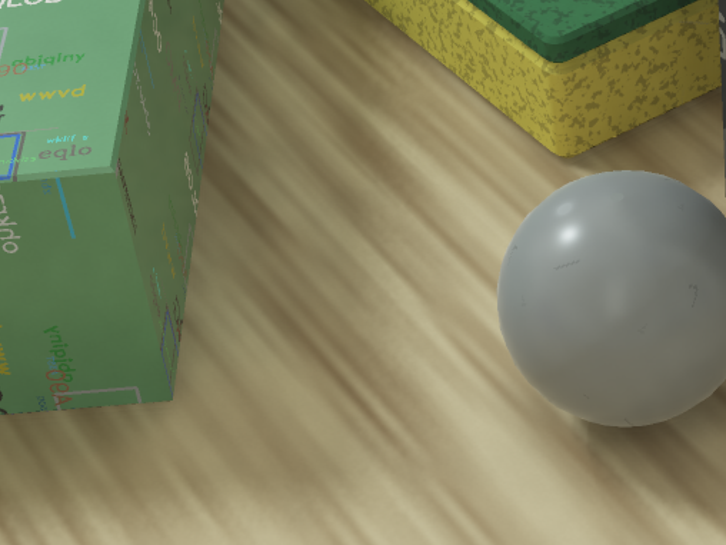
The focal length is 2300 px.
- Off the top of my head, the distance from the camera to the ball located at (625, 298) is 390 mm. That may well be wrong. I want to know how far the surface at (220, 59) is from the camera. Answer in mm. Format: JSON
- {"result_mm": 498}
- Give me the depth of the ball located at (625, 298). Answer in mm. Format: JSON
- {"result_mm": 365}
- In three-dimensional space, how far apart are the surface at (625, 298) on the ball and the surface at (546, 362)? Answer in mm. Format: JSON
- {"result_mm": 18}
